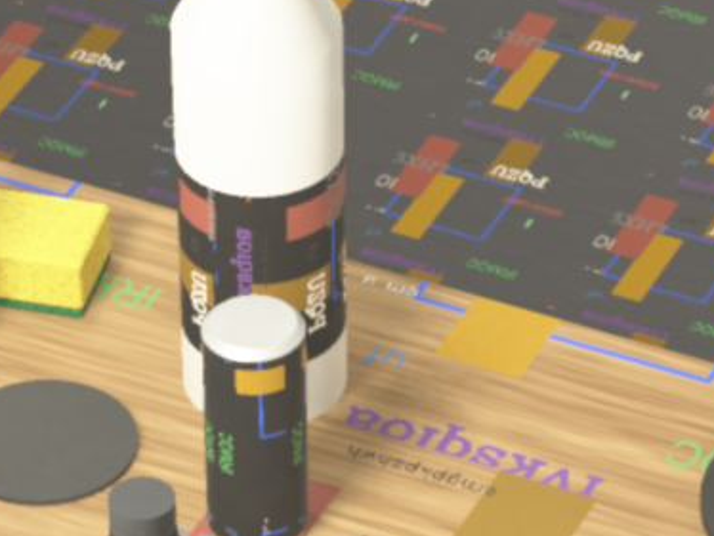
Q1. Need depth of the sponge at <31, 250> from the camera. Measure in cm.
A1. 319 cm

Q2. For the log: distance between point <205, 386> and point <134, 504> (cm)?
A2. 41 cm

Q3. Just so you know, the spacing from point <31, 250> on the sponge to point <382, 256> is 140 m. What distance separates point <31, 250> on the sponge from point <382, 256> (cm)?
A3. About 143 cm, going by the photo. Is 140 m a typo?

